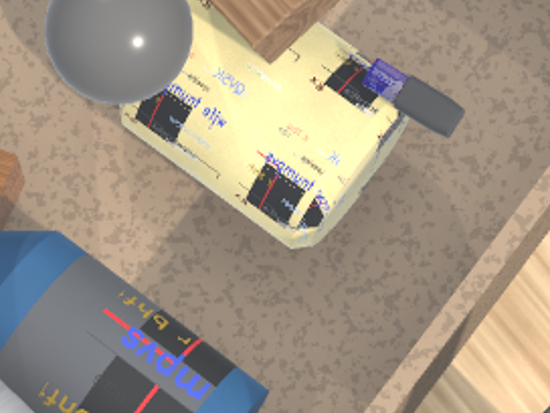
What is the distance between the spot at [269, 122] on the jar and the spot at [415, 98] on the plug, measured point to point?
~0.057 m
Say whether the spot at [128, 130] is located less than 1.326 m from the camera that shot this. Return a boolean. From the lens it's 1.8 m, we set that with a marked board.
false
